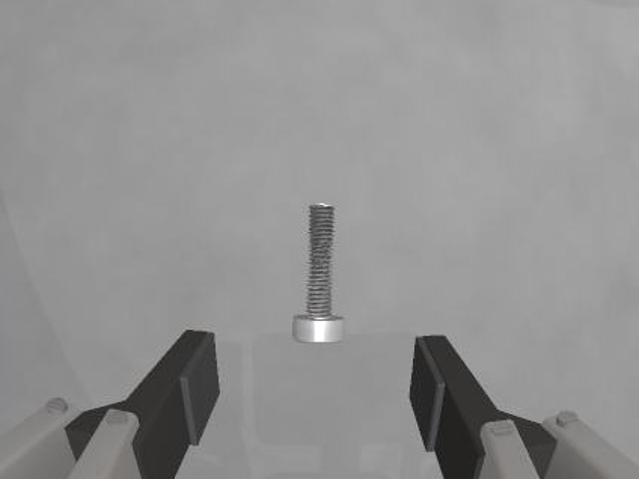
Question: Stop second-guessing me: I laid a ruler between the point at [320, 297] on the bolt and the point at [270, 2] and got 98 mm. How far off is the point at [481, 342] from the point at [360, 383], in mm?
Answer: Around 40 millimetres.

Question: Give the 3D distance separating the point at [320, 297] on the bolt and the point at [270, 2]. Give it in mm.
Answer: 98 millimetres.

